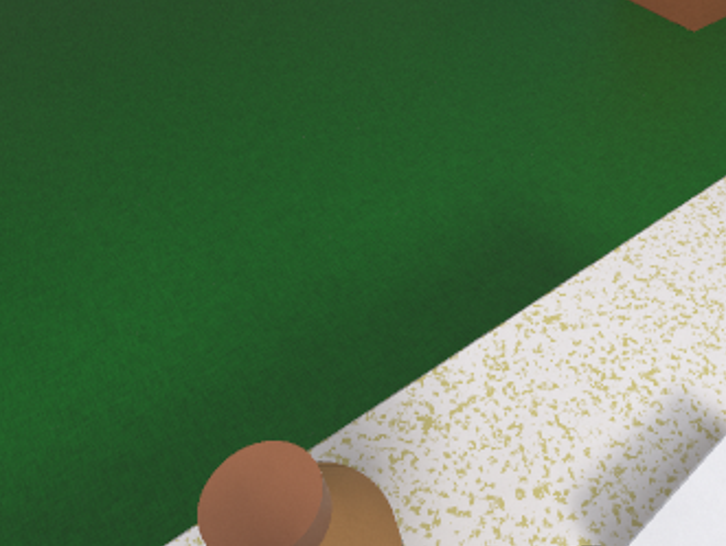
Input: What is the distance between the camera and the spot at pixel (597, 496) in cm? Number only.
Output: 28.7
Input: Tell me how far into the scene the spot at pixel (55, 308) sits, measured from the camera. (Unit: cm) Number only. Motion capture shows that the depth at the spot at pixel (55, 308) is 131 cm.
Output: 131
